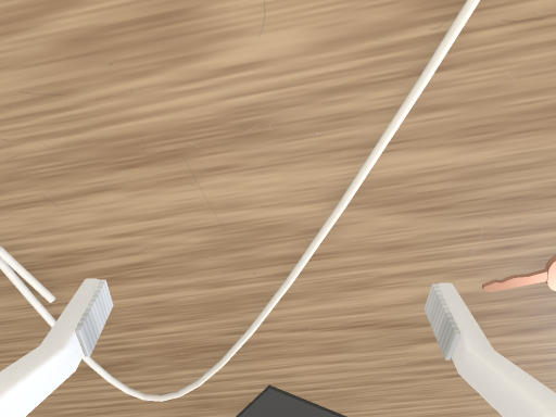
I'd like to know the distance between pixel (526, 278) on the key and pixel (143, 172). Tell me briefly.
19.1cm or so.
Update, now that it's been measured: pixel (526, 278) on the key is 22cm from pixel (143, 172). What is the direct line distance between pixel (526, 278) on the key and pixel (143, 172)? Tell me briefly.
Straight line: 22cm.
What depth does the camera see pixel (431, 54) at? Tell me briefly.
16.7cm.
